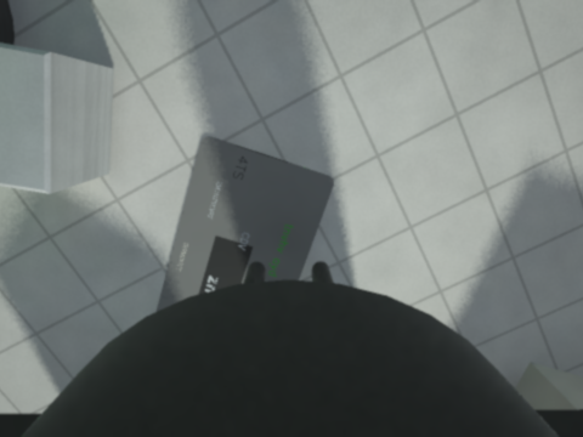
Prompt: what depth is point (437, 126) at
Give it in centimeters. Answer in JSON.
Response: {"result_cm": 14.3}

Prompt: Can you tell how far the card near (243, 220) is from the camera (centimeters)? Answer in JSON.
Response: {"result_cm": 15}

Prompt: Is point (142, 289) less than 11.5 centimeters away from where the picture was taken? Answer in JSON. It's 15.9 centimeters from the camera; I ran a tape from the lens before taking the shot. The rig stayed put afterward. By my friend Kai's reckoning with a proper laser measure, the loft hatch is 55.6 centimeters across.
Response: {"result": false}

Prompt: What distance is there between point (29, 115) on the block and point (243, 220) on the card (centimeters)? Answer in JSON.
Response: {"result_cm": 7.7}

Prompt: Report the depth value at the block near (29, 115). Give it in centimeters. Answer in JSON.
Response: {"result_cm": 10.1}

